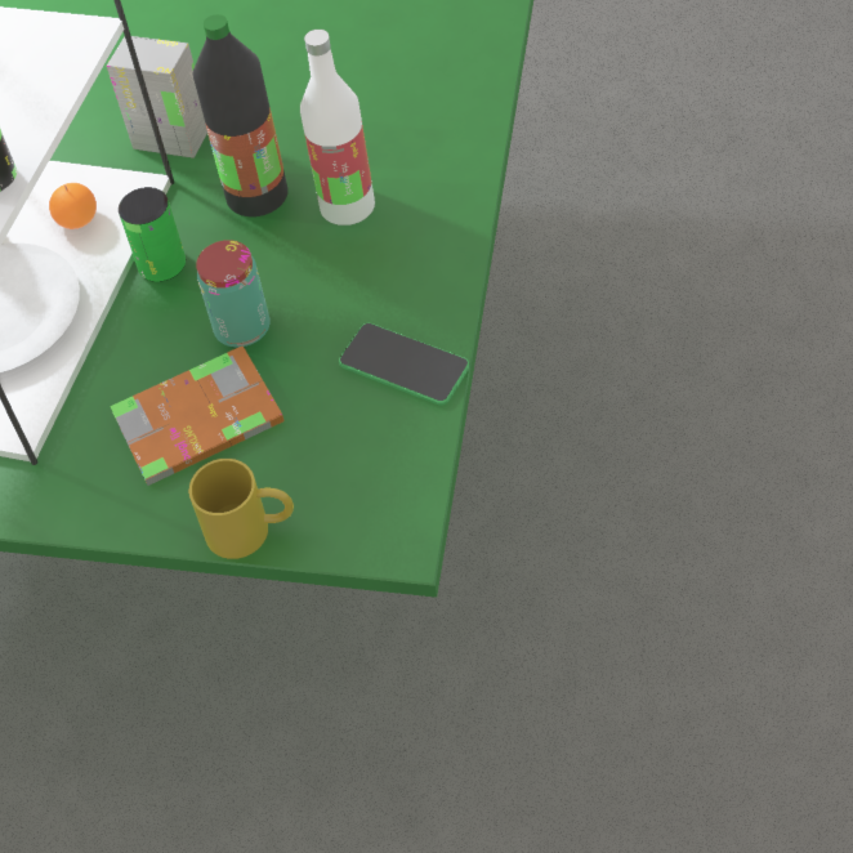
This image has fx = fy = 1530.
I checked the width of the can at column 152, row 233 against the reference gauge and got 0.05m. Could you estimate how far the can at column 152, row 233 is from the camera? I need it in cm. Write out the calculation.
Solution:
Actual span = 5.0 cm (your figure)
Endpoints: (129, 241), (176, 226)
Span in pixels = sqrt((176 - 129)^2 + (241 - 226)^2) = 49 px
Depth = focal length * actual span / span in pixels = 1530 * 5.0 / 49 = 156.1 cm
